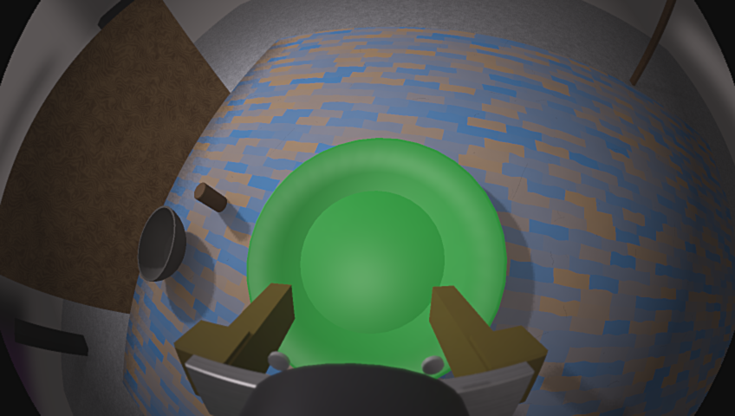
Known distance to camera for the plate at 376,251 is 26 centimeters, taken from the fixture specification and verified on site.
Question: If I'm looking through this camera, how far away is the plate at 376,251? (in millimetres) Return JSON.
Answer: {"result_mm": 260}

